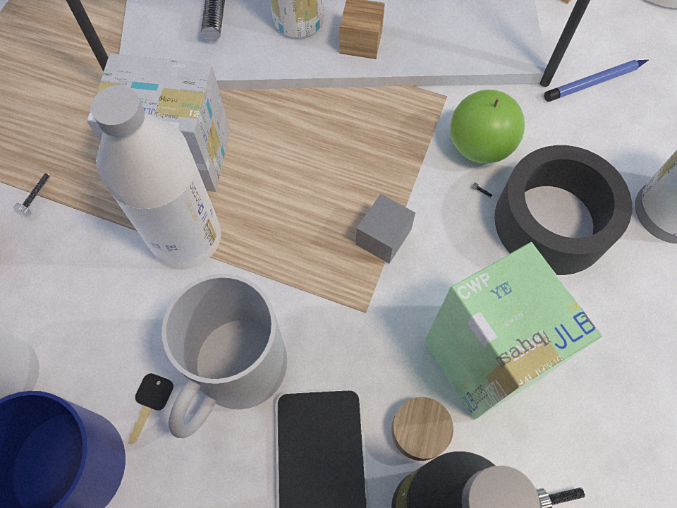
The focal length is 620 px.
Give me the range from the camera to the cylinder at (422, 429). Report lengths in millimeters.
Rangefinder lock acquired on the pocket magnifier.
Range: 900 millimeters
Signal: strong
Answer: 479 millimeters.
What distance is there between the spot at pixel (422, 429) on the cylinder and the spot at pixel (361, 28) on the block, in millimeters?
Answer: 372 millimeters.
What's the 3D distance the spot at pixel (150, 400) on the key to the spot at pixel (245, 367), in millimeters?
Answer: 80 millimeters.
